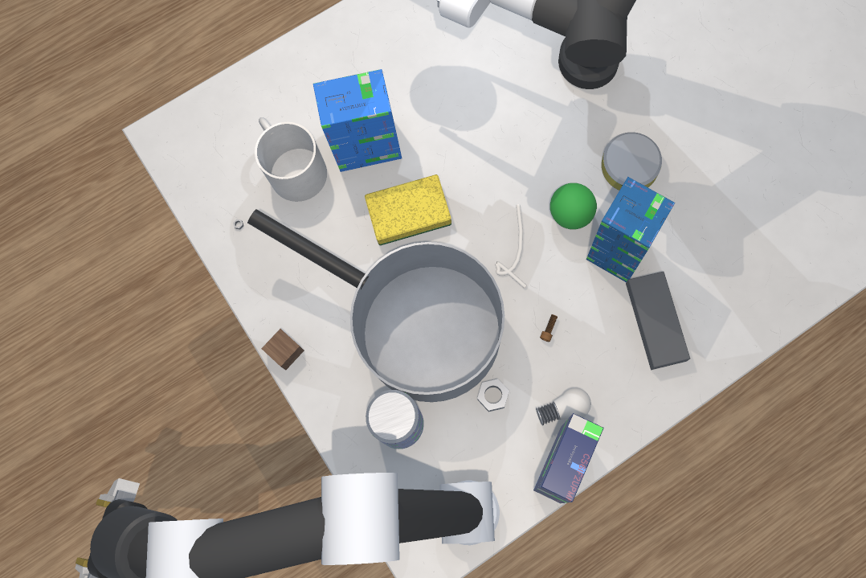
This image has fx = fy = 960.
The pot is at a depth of 4.4 feet.
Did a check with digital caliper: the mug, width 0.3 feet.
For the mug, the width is 0.3 feet.
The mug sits 4.9 feet from the camera.
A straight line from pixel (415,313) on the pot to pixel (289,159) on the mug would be 1 foot long.
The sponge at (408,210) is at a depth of 4.7 feet.
